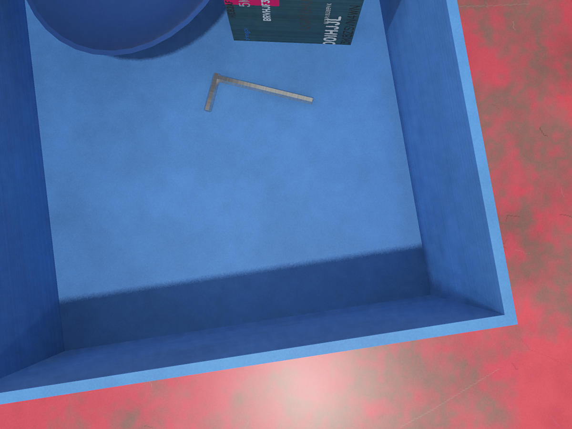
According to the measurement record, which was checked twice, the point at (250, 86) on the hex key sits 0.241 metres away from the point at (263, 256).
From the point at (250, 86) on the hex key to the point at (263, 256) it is 0.241 metres.
